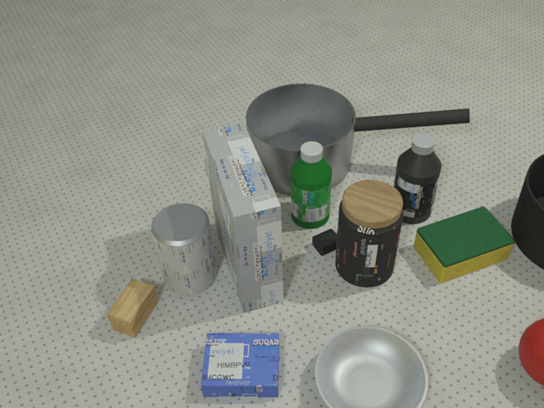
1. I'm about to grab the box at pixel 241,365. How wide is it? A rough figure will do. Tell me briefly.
9 centimeters
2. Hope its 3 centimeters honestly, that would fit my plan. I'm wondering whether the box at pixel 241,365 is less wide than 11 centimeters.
Yes
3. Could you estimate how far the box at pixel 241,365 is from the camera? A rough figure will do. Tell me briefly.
Close to 73 centimeters.
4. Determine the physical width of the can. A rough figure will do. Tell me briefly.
Just about 7 centimeters.
